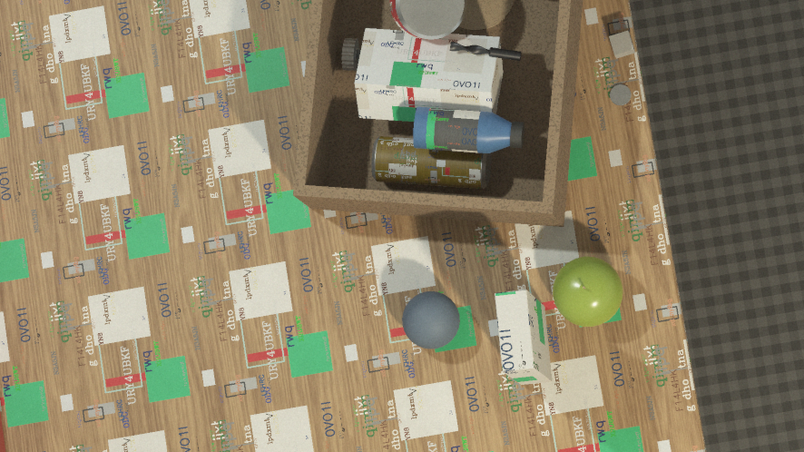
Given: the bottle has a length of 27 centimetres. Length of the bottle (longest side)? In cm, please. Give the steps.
Actual span ≈ 27.0 cm (from the question)
There's nothing to calculate: the length is 27.0 cm.
